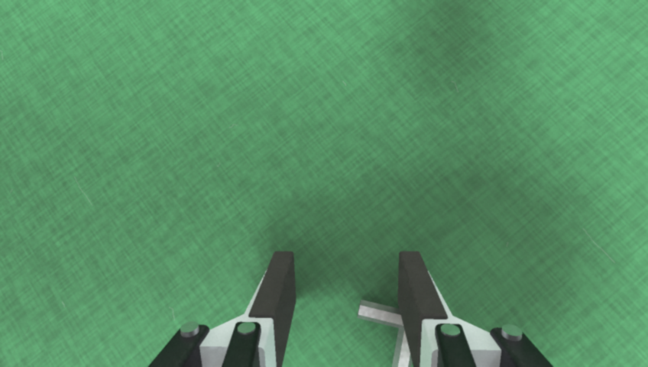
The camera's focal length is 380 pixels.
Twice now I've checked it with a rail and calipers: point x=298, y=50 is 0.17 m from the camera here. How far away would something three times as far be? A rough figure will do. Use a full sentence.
Going by the figure you gave, it's 0.51 m.
